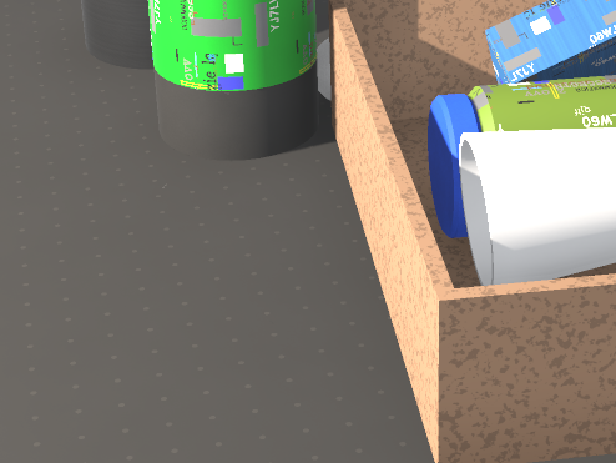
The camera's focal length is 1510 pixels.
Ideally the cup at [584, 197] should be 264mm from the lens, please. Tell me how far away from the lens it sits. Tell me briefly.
The cup at [584, 197] sits about 604mm away.
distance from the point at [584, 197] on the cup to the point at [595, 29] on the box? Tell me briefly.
~119mm
